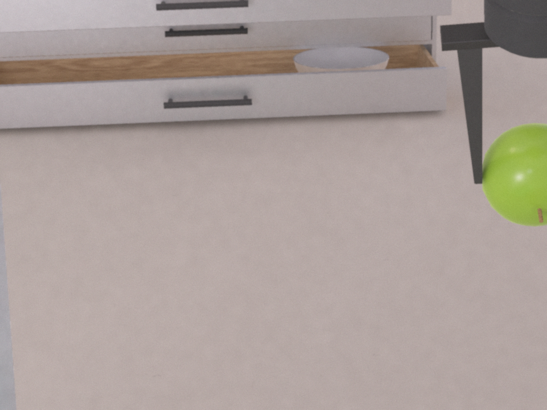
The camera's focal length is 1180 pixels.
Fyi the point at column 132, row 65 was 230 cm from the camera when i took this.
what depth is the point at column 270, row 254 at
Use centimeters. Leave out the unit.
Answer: 152
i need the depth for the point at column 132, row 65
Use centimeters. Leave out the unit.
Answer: 230
